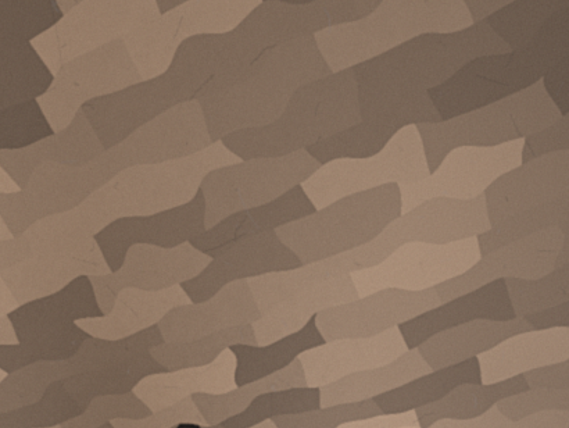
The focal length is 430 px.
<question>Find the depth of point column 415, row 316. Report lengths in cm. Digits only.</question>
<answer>20.8</answer>
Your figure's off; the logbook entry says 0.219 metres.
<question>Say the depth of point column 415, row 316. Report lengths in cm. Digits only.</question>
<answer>21.9</answer>
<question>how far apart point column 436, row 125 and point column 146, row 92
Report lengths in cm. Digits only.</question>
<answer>12.8</answer>
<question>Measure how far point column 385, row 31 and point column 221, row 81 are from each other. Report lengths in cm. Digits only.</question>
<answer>7.2</answer>
